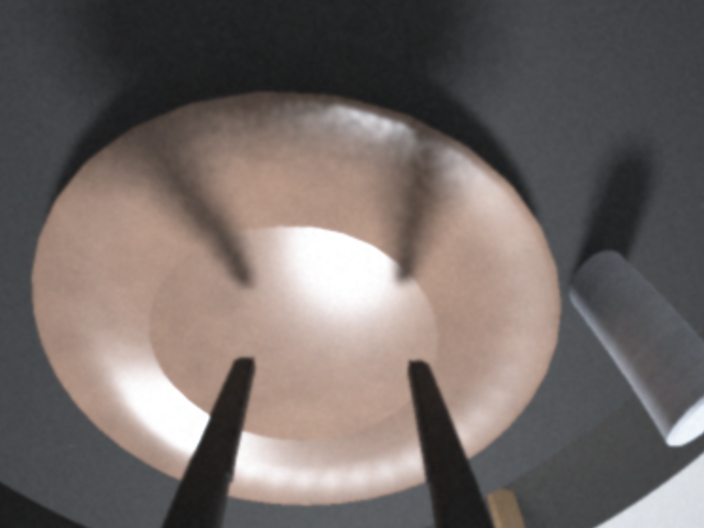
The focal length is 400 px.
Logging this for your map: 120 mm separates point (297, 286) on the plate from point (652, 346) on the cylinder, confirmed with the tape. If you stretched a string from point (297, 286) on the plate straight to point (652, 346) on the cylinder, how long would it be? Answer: 120 mm
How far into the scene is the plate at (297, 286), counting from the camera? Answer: 135 mm
